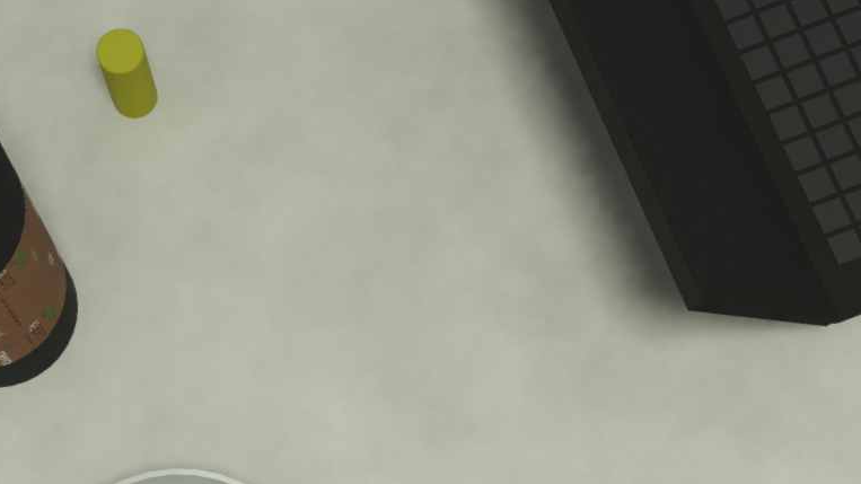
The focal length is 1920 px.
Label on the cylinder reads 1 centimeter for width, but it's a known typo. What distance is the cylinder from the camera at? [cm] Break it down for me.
Real span ≈ 2.4 cm
Edge pixels: (105, 80), (149, 66)
Apparent span = √((149 − 105)² + (80 − 66)²) = 46 px
Distance from the camera = focal length × real span / apparent span = 1920 × 2.4 / 46 = 100.2 cm
